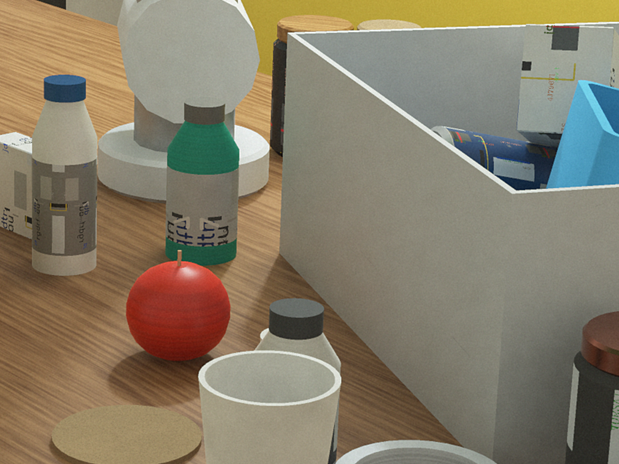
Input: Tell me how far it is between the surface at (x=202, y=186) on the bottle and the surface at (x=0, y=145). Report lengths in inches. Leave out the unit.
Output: 6.8
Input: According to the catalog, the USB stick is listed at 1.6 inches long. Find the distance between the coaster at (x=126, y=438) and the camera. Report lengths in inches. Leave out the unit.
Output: 45.5
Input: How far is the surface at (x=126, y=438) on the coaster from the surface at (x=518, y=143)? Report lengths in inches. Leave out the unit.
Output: 15.1
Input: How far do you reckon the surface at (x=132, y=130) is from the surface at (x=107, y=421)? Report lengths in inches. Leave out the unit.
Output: 21.1
